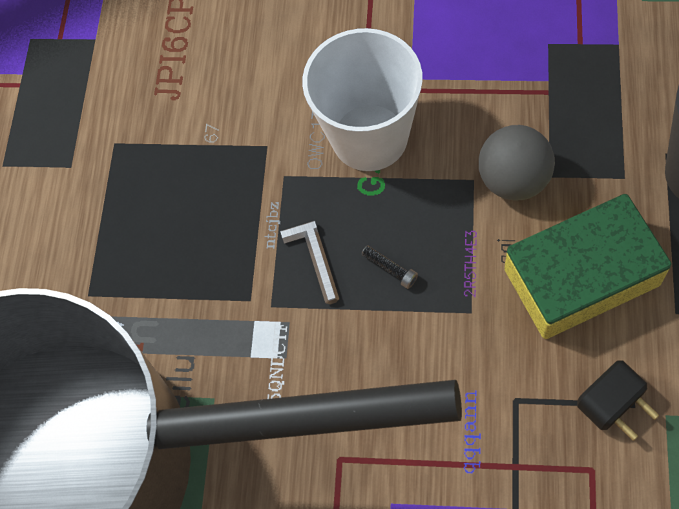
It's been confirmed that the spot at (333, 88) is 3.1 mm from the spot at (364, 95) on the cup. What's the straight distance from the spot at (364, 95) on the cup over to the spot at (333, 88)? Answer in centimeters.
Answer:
3.1 mm can't be right. It looks like about 3.1 centimeters.
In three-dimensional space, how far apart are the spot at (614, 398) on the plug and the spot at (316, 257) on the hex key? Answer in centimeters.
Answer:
21.4 centimeters.
